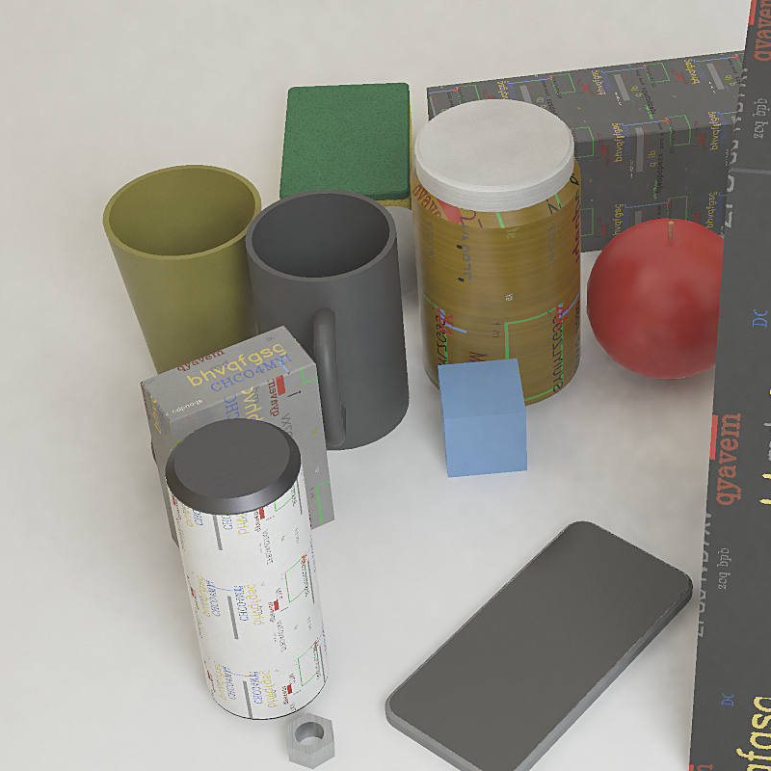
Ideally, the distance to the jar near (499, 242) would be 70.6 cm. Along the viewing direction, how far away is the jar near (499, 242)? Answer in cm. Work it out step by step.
Physical size ≈ 7.9 cm
Edge pixels: (415, 252), (580, 252)
Apparent size = 580 - 415 = 165 px
Focal length ≈ 1910 px
Depth = focal length × physical size / apparent size = 1910 × 7.9 / 165 = 91.4 cm
